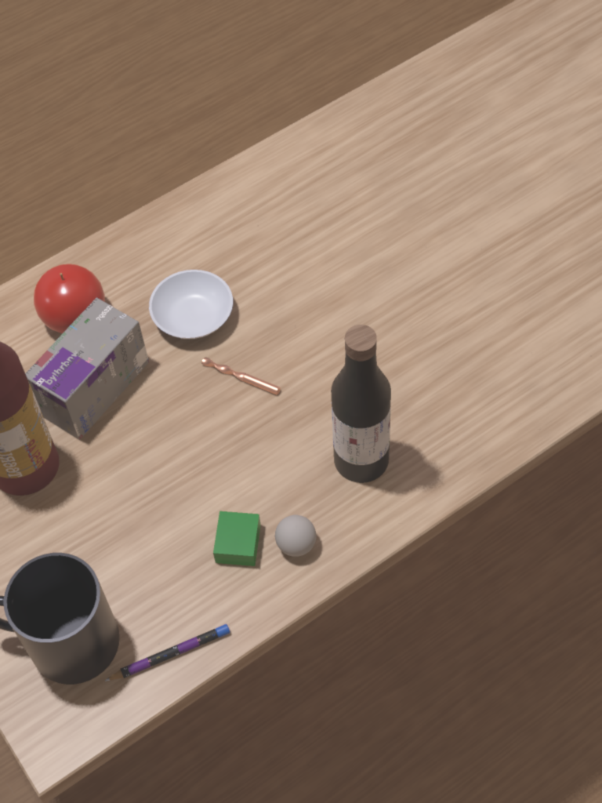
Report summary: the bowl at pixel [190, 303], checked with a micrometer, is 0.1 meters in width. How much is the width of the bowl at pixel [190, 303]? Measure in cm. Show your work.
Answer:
Actual size = 10.0 cm (given)
So the width is 10.0 cm.
